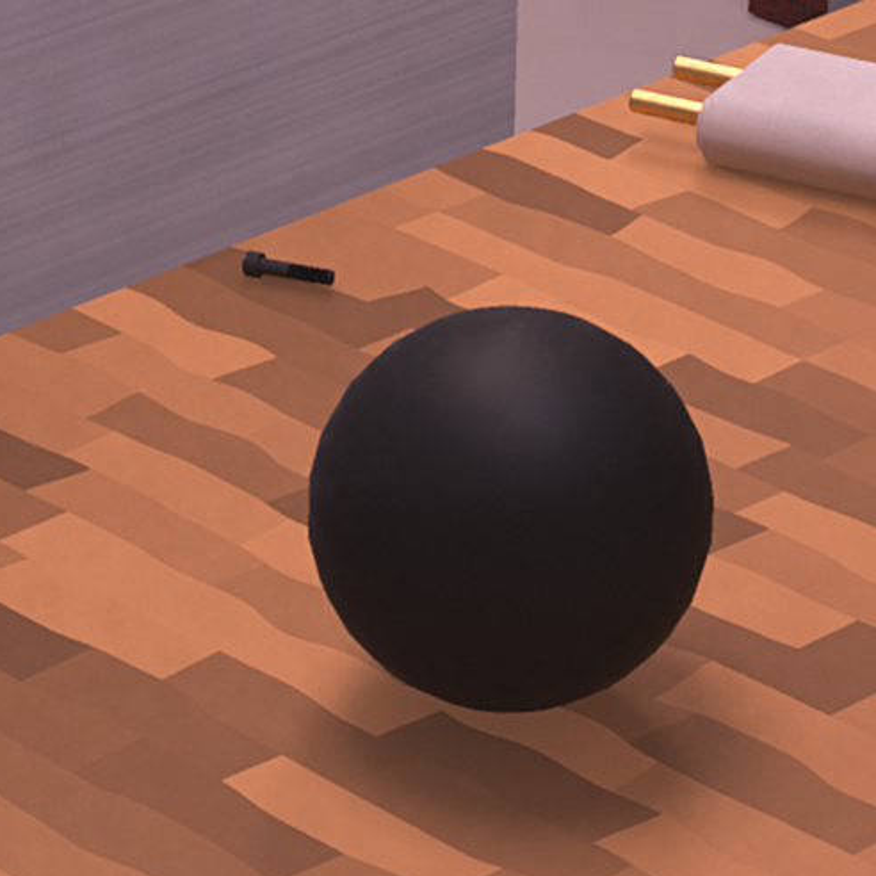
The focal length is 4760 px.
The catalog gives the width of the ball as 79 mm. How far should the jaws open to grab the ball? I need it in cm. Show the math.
Real size ≈ 7.9 cm, as given
No estimate is needed, so the answer is 7.9 cm.
